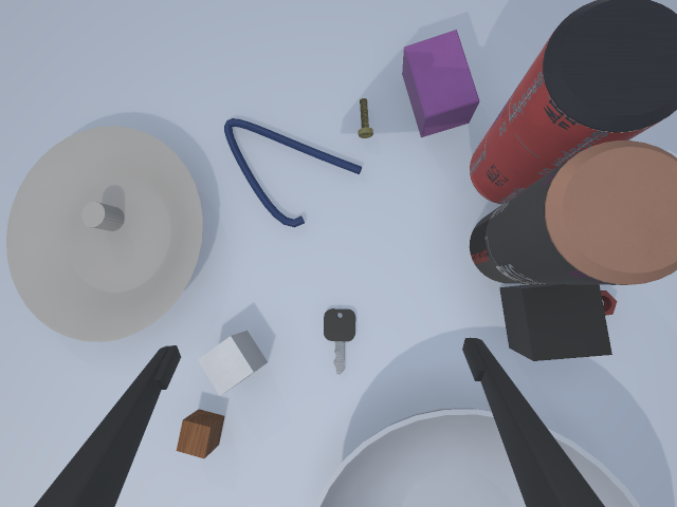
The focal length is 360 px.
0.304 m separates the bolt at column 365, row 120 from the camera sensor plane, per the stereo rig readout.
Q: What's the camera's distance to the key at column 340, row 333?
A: 0.297 m
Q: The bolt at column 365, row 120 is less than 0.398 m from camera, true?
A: yes
